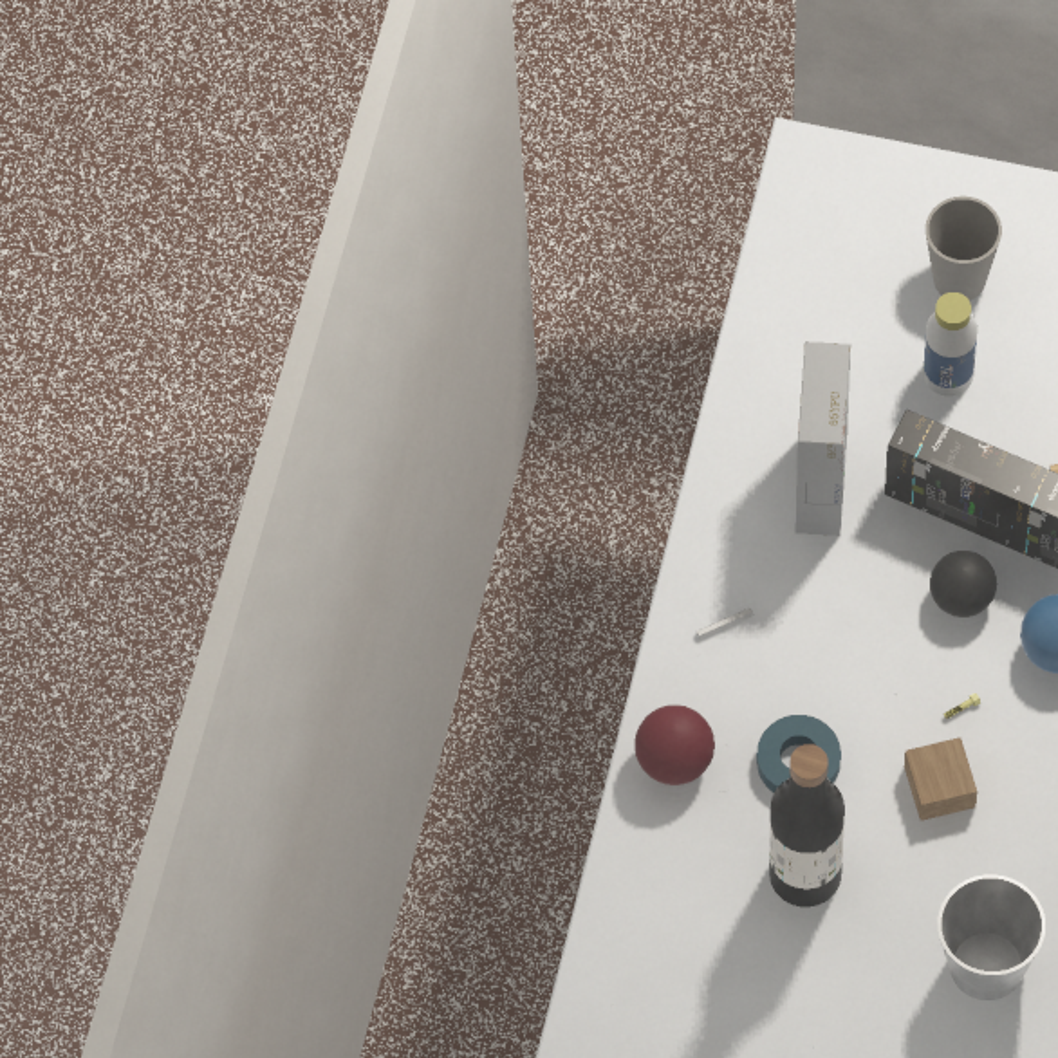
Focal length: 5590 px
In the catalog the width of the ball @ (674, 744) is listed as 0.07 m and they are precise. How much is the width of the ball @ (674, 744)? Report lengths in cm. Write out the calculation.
Physical size ≈ 7.0 cm (given)
So the width is 7.0 cm.
